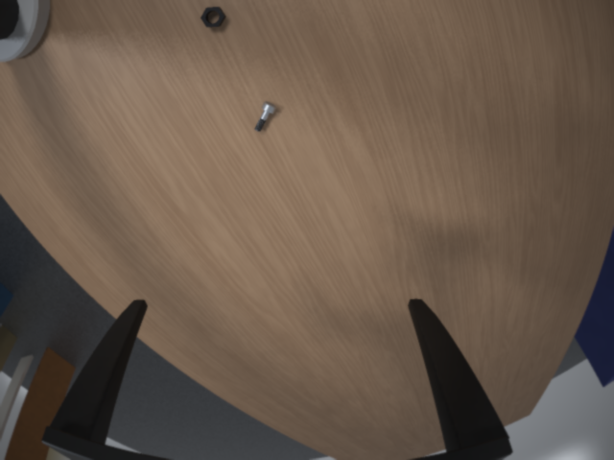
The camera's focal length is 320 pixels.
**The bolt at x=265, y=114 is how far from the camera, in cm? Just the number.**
24.3

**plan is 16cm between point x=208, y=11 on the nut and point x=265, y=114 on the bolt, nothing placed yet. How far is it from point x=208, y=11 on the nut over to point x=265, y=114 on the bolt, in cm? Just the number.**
9.6

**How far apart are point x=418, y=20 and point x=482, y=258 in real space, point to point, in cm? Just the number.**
29.3

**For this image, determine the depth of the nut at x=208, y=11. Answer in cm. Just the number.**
19.1

